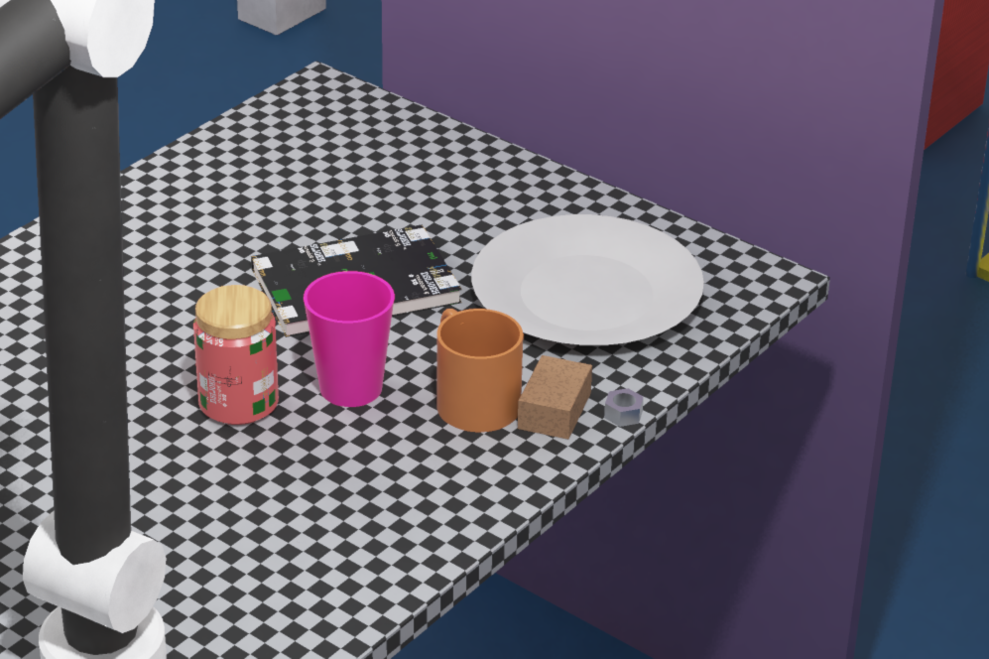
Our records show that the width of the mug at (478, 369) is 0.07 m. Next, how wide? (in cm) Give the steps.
Physical span = 7.0 cm (from the question)
There's nothing to calculate: the width is 7.0 cm.
